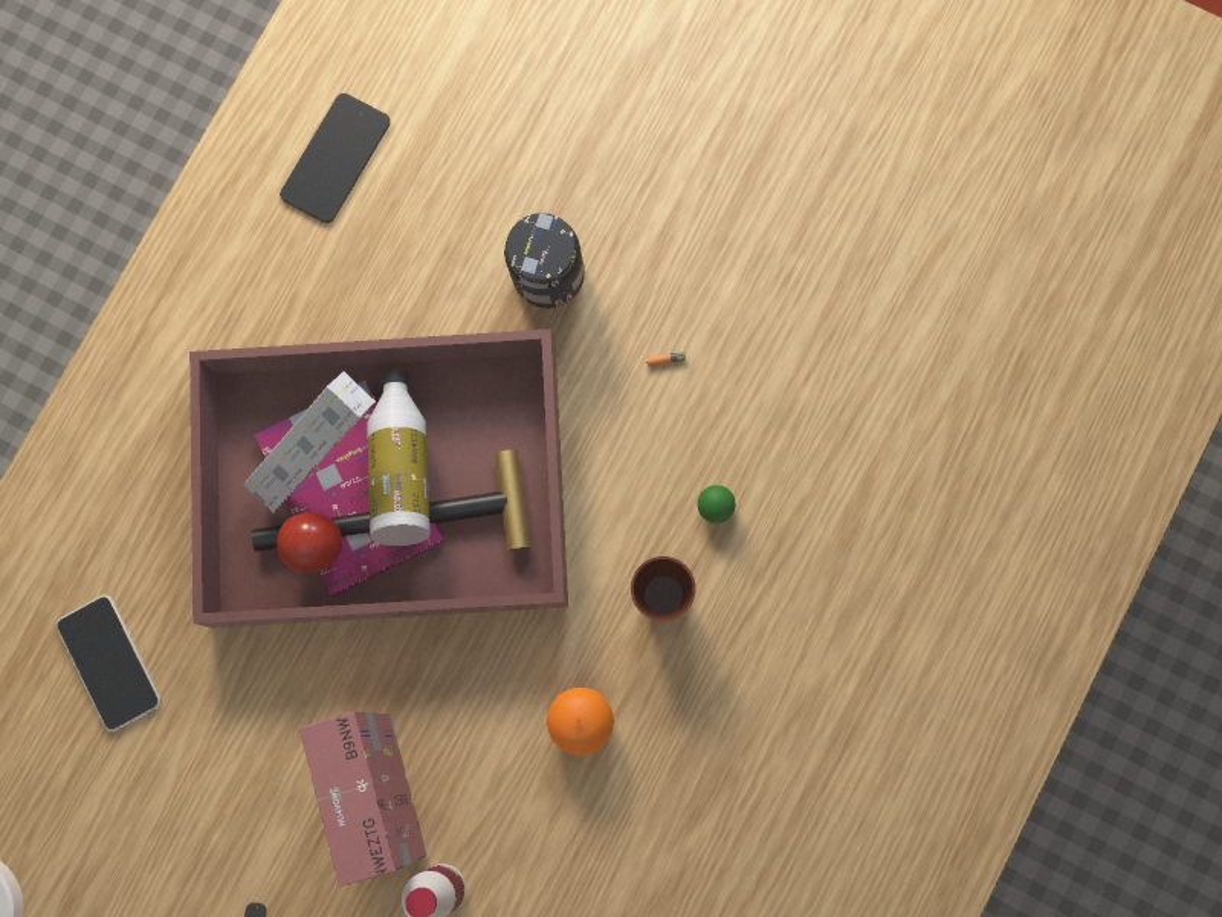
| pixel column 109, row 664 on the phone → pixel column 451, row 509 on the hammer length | 42 cm |
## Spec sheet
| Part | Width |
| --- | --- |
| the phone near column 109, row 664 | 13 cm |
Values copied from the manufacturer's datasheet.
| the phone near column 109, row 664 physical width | 13 cm |
